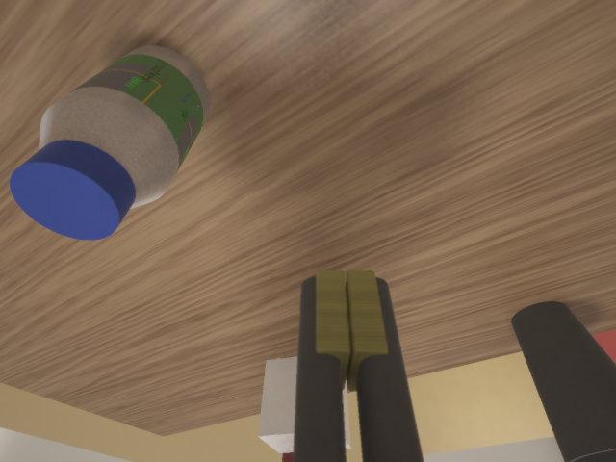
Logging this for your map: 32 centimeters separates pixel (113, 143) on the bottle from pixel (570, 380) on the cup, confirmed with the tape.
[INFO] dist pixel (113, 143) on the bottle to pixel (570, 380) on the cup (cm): 32
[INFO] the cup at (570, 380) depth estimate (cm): 24
